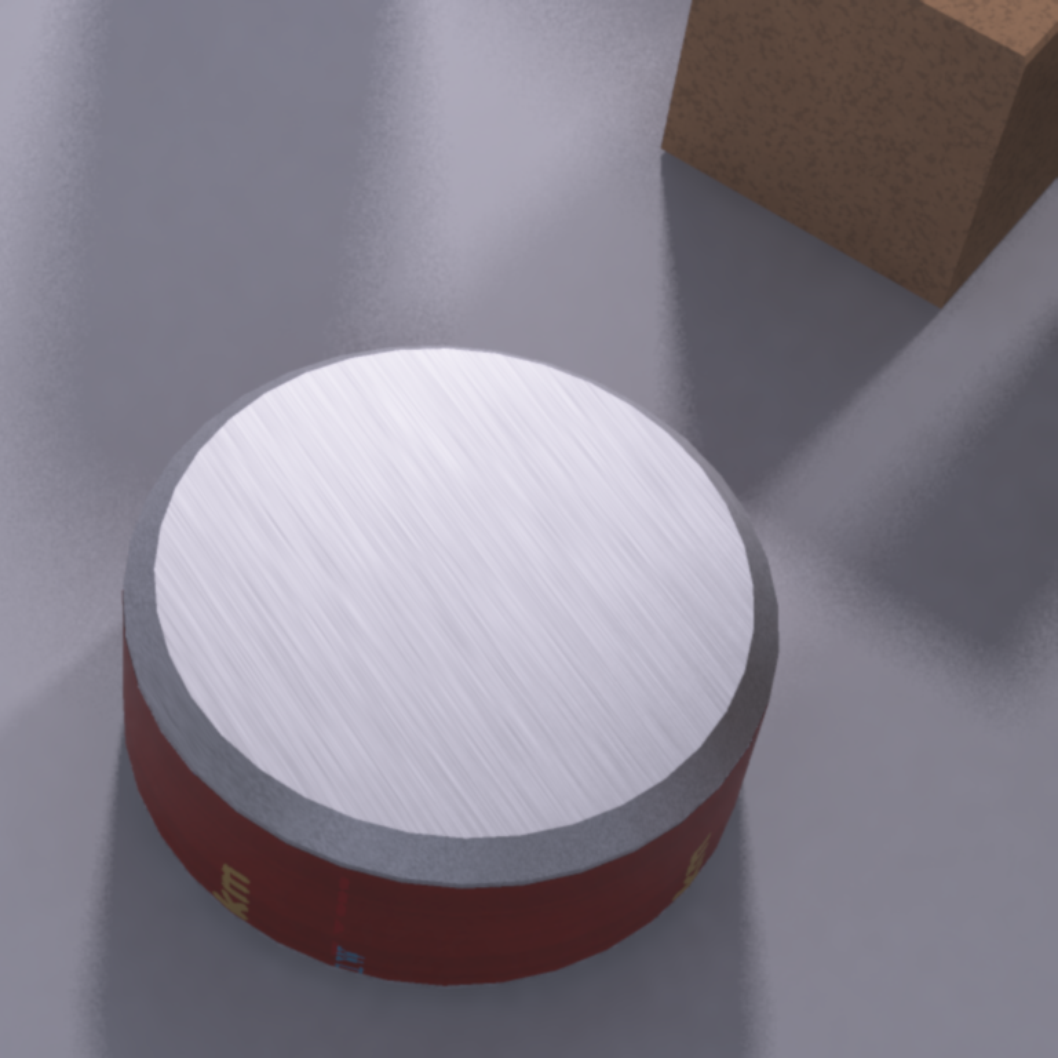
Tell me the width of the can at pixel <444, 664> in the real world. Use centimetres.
8.3 cm

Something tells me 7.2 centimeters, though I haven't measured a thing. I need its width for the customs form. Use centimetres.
8.3 cm

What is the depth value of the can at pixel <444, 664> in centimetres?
35.1 cm

